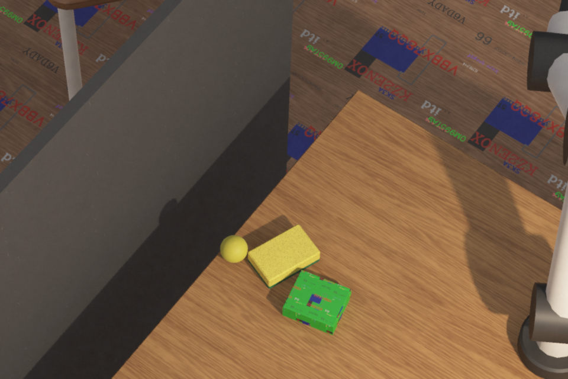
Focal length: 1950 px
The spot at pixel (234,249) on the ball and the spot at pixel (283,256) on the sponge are 0.08 m apart.
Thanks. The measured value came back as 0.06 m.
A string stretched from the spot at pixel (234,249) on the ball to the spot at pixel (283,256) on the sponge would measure 0.06 m.
